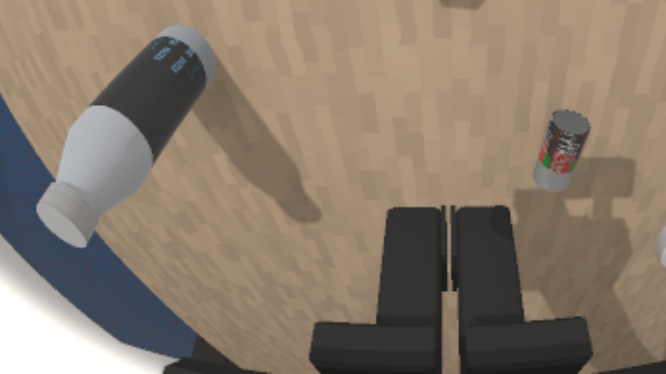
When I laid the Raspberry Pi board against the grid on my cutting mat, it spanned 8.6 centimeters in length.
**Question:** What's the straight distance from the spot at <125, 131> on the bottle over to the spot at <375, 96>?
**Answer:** ~14.5 centimeters.

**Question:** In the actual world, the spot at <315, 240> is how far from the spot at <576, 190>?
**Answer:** ~22.9 centimeters.

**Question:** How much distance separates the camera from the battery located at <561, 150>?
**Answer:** ~21.4 centimeters.

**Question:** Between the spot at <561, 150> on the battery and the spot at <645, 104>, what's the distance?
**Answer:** ~7 centimeters.

